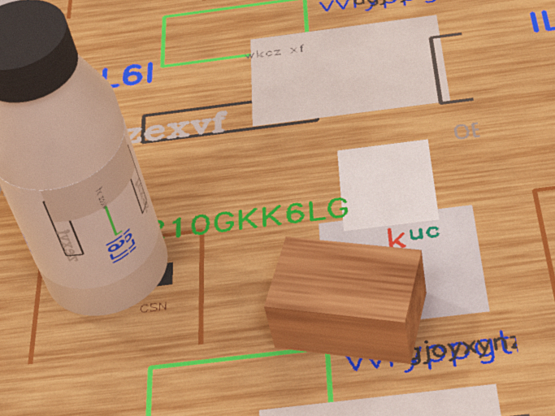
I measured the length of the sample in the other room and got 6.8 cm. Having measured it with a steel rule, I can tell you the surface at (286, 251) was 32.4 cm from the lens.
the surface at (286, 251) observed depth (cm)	32.4
